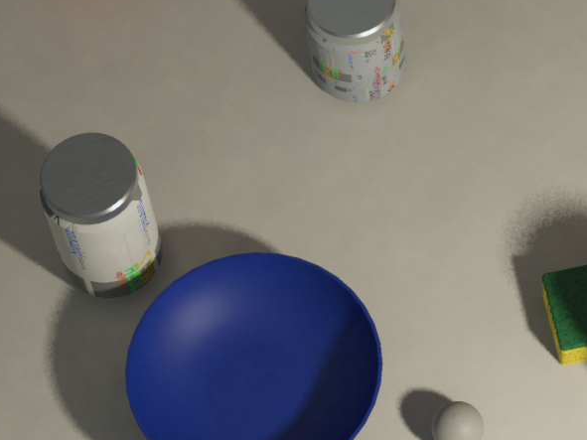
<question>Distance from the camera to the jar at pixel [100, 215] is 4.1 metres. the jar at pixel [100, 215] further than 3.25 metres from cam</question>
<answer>Yes</answer>
